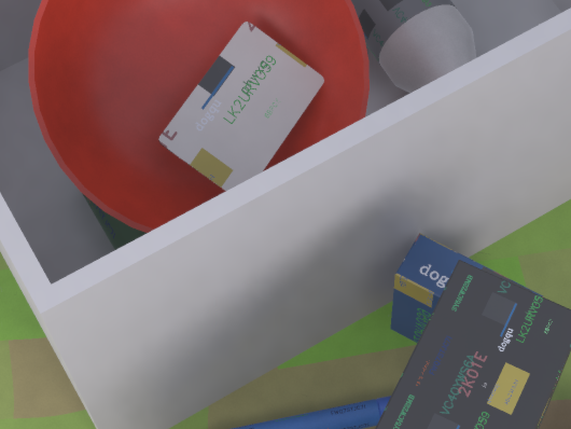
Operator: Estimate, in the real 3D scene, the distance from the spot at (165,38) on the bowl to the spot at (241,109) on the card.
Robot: 61 millimeters
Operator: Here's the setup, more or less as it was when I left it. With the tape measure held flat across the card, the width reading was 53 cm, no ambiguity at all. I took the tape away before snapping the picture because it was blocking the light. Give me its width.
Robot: I think there's been a mix-up: it looks like 53 millimeters, not 53 cm.
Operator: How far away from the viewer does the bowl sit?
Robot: 804 millimeters
